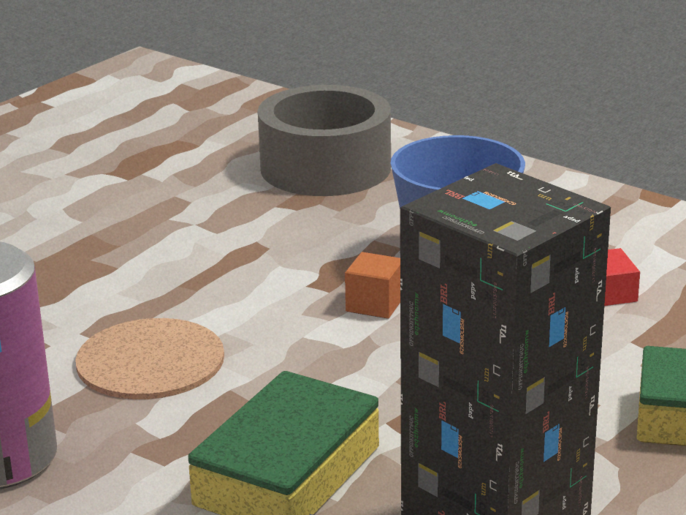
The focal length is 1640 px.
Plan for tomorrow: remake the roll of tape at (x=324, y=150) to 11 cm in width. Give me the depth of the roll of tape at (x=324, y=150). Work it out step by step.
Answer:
True size ≈ 9.7 cm
Opposite edges: (258, 140), (390, 140)
Size in pixels = 390 - 258 = 132 px
Depth = focal length · true size / size in pixels = 1640 · 9.7 / 132 = 120.5 cm
